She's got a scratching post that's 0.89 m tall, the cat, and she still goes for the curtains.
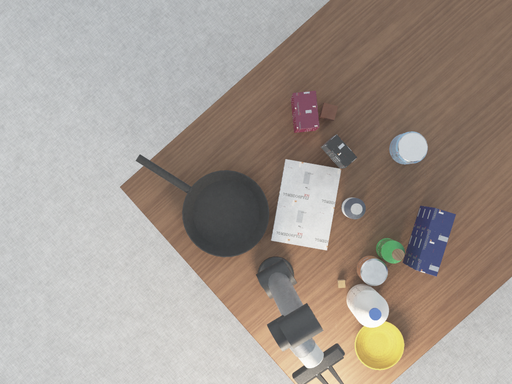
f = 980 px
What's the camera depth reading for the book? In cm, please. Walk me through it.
True size ≈ 22.9 cm
Edge pixels: (299, 245), (313, 164)
Size in the image = √((313 − 299)² + (245 − 164)²) = 82 px
Depth = focal length × true size ÷ size in the image = 980 × 22.9 ÷ 82 = 273.7 cm
